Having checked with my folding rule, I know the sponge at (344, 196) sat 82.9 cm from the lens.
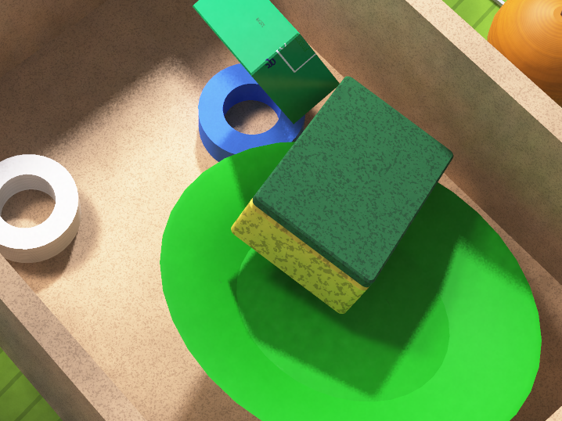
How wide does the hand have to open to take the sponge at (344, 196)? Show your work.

Depth = 82.9 cm (from the question)
Opposite edges: (288, 151), (402, 237)
Size in the image = √((402 - 288)² + (237 - 151)²) = 143 px
Focal length ≈ 1490 px
True size = depth × size in the image / focal length = 82.9 × 143 / 1490 = 8.0 cm
